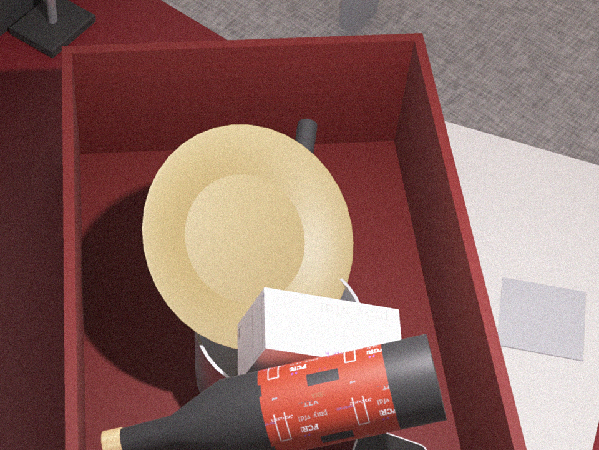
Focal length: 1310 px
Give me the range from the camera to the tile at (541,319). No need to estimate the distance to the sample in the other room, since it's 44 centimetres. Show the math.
Actual size: about 9.1 cm
Edge pixels: (500, 311), (584, 326)
Size in pixels = sqrt((584 - 500)^2 + (326 - 311)^2) = 85 px
Depth = focal length * actual size / size in pixels = 1310 * 9.1 / 85 = 140.2 cm
